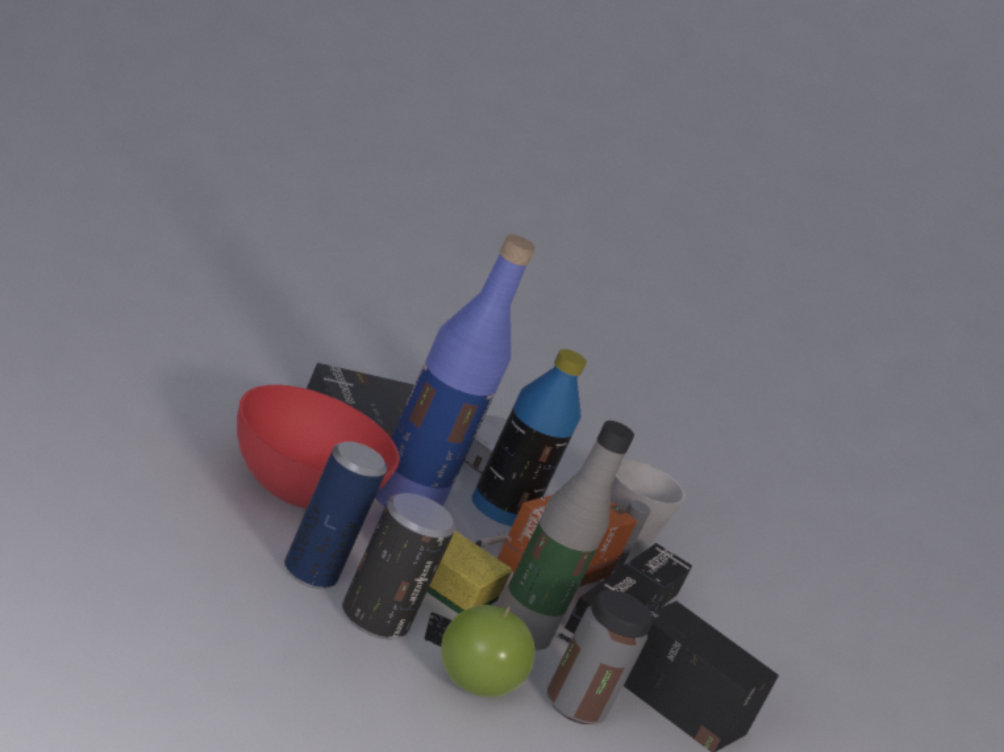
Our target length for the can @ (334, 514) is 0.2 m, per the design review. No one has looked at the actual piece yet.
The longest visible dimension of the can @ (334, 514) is 0.14 m.
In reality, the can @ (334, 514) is 0.05 m wide.
